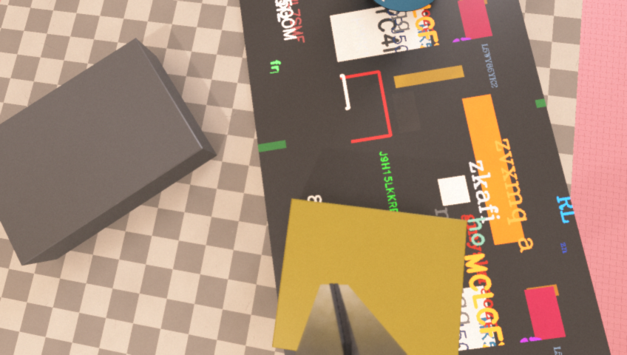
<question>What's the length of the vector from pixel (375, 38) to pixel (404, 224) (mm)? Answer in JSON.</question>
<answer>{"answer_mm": 163}</answer>
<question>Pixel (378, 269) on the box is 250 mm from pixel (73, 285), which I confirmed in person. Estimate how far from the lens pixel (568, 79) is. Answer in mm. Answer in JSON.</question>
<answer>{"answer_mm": 229}</answer>
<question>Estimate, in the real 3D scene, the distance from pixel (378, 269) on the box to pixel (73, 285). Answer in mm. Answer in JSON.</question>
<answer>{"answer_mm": 250}</answer>
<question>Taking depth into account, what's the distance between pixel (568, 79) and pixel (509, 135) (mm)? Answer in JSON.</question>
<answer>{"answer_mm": 70}</answer>
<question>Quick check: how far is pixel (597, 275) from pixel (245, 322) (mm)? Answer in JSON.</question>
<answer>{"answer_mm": 1107}</answer>
